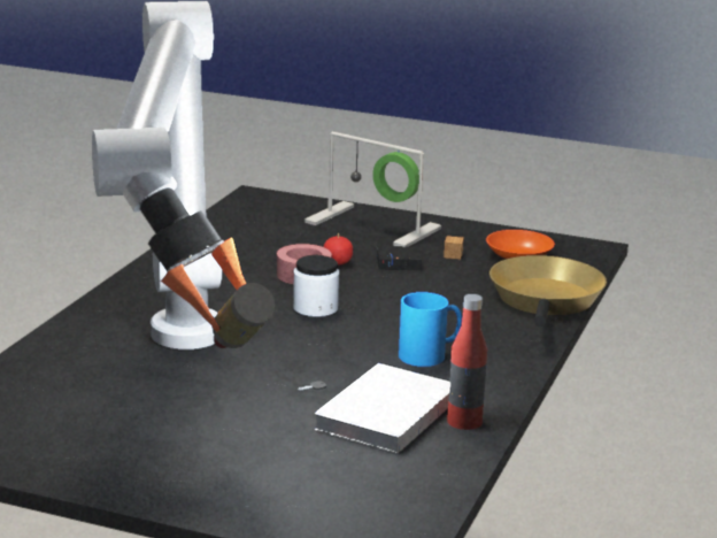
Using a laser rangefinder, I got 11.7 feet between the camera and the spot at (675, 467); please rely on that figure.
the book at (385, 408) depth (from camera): 6.8 feet
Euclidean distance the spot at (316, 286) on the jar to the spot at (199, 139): 1 foot
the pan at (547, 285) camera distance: 8.5 feet
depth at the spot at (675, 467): 11.7 feet
